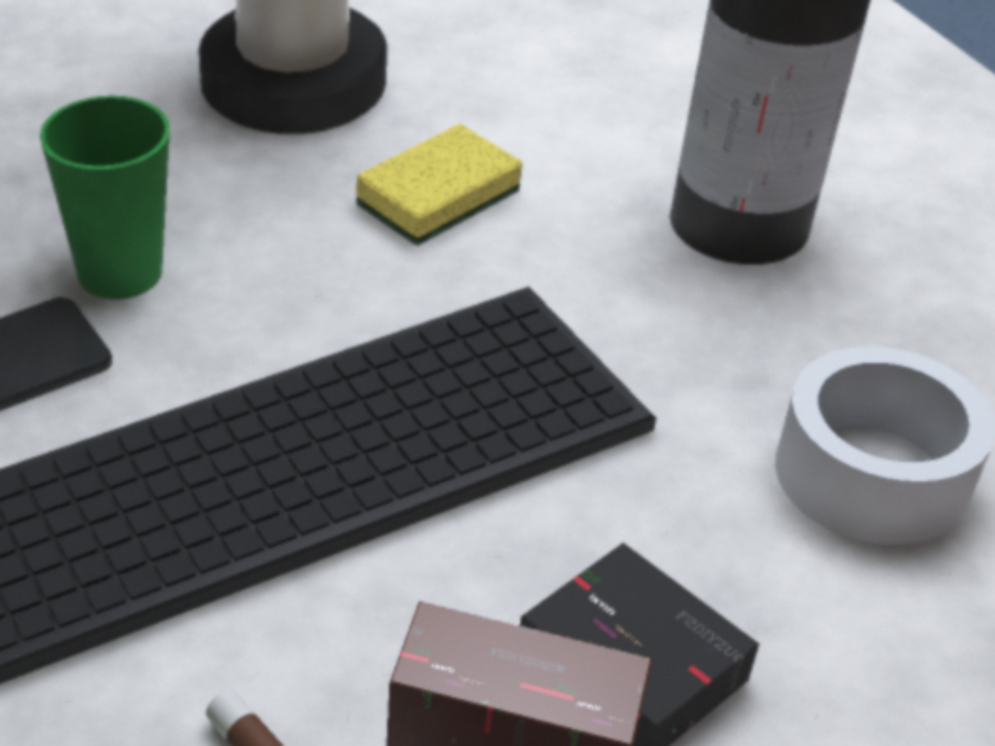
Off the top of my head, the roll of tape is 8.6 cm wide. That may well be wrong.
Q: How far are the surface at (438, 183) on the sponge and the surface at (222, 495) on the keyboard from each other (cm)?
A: 29.7 cm
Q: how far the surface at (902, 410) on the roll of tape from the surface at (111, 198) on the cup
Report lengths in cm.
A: 45.7 cm
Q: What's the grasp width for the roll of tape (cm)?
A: 9.8 cm
